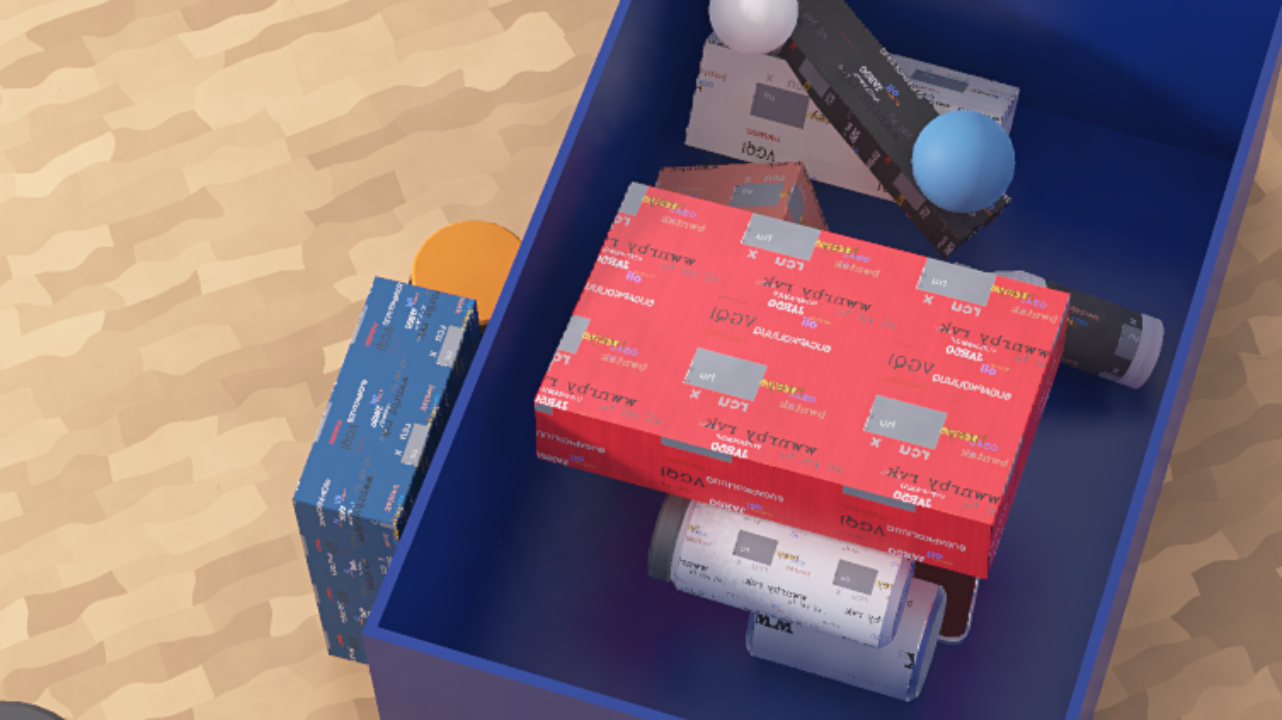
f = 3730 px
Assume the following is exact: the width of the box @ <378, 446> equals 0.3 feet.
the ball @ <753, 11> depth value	10.5 feet.
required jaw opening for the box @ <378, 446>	0.3 feet.
